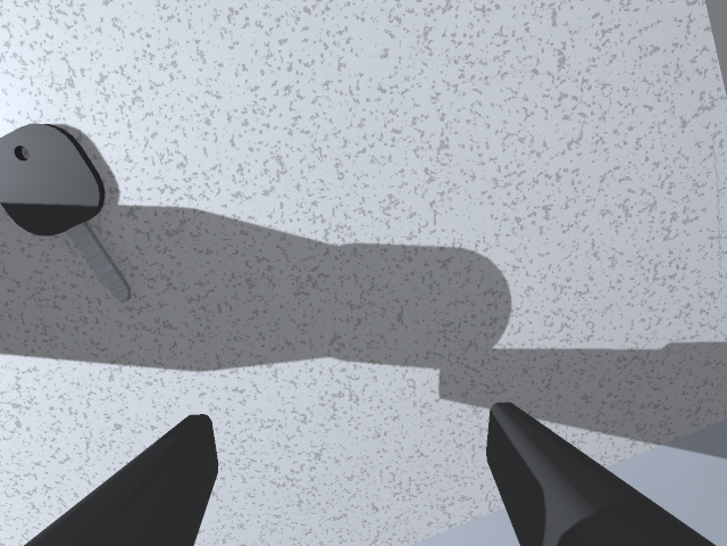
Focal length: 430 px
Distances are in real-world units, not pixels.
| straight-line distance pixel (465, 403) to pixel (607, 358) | 4.9 cm. |
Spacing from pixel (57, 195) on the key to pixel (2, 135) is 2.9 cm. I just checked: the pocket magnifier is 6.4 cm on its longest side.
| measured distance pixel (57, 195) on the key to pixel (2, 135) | 2.9 cm. |
